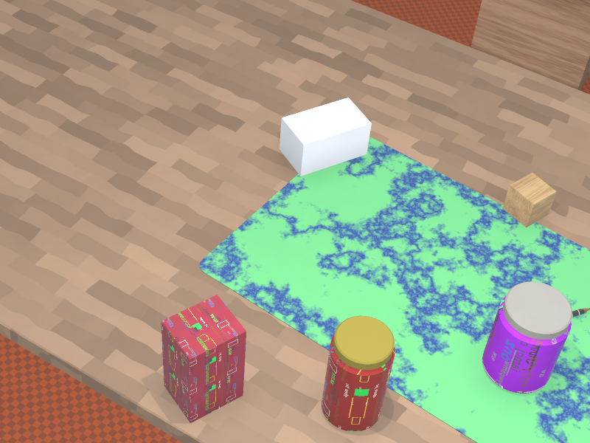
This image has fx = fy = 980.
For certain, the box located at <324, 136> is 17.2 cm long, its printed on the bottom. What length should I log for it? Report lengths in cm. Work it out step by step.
Real span = 17.2 cm, as given
So the length is 17.2 cm.
